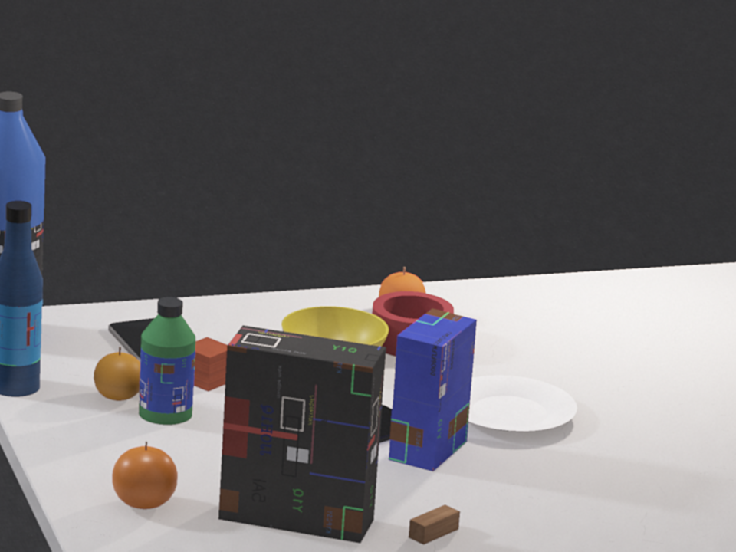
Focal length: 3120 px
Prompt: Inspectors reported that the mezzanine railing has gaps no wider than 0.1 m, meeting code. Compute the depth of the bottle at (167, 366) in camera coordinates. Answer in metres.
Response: Roughly 3.6 m.

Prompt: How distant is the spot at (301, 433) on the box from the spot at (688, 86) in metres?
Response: approx 4.5 m

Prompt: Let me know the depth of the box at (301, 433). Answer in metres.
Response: Roughly 3.4 m from the viewpoint.

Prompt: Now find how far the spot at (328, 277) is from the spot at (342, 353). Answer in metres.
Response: Approximately 3 m.

